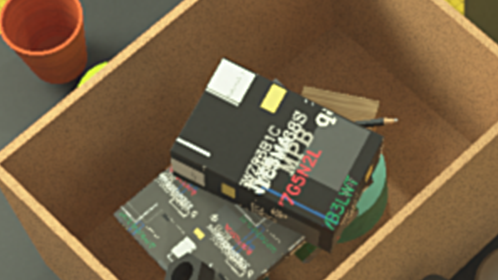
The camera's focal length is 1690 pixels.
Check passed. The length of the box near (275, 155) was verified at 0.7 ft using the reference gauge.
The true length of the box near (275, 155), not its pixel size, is 0.7 ft.
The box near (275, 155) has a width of 0.5 ft.
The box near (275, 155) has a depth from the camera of 6.3 ft.
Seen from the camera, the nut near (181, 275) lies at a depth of 6.4 ft.
